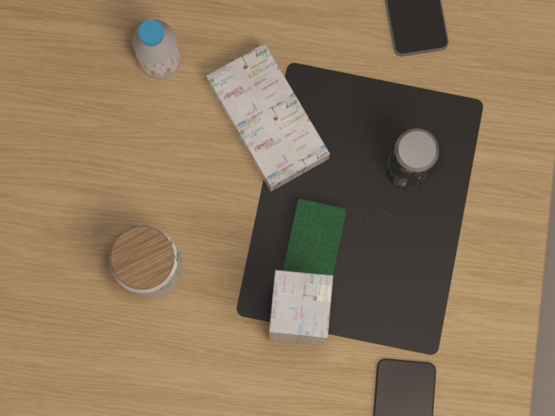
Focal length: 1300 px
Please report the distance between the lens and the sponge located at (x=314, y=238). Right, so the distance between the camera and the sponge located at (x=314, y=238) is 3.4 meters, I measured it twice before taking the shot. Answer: 3.4 meters
